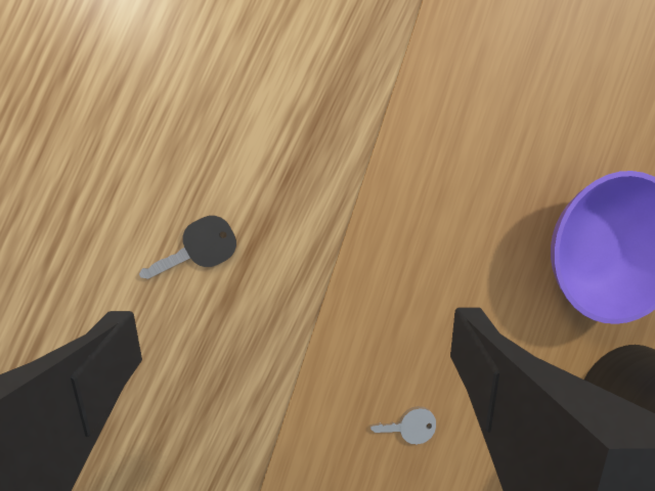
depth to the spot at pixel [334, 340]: 25.1 cm
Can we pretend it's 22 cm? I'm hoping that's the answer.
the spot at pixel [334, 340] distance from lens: 25.1 cm
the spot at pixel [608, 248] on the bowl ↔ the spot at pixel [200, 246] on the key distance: 25.6 cm
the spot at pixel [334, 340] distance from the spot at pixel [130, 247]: 12.7 cm
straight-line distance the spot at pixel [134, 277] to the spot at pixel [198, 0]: 15.3 cm
